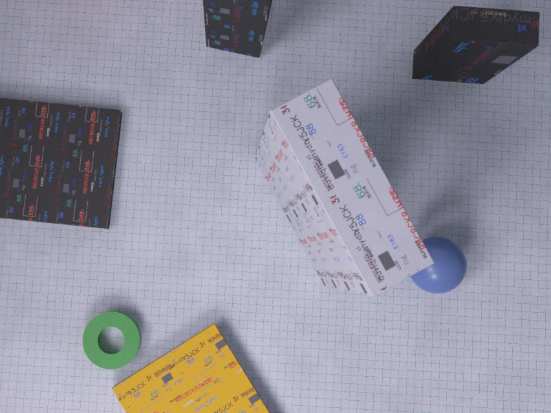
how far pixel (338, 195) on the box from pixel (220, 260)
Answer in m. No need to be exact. 0.32 m.
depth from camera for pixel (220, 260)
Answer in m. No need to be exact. 0.91 m.
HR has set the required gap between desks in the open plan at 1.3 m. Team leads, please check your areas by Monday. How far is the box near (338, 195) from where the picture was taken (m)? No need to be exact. 0.63 m.
